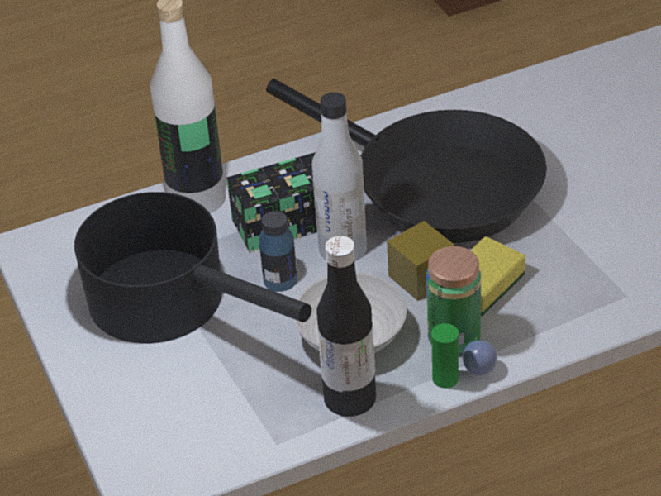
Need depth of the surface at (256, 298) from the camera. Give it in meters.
1.88
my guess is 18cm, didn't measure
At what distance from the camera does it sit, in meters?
1.88
